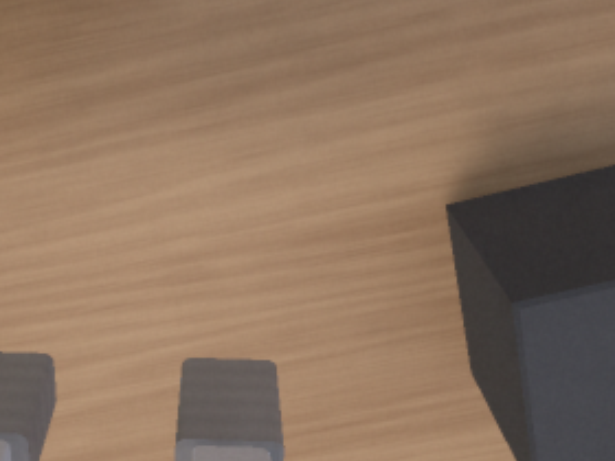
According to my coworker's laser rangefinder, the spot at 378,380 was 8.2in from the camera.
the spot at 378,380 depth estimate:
8.2in
